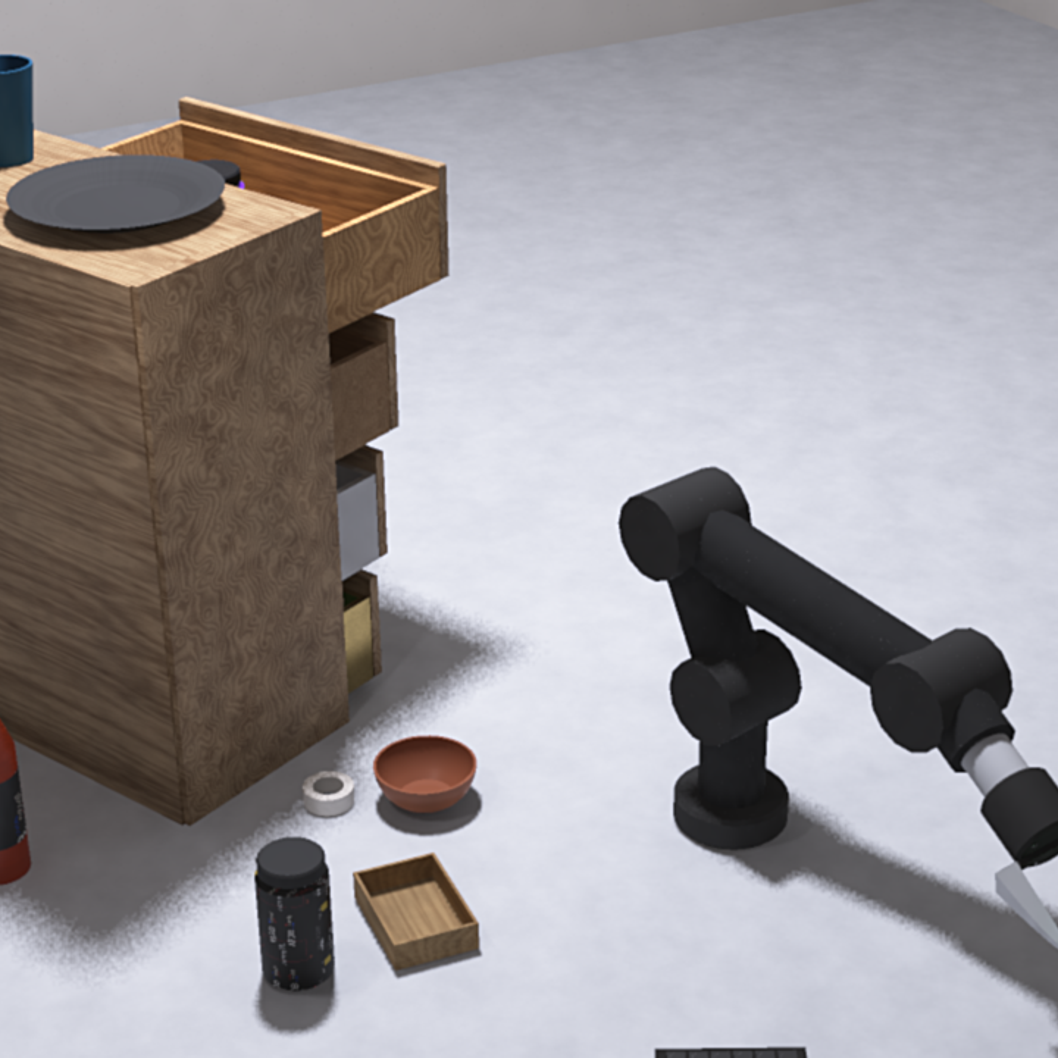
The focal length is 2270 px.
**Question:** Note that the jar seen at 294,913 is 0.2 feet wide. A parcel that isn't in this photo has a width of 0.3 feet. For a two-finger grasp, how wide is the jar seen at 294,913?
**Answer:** 0.2 feet.

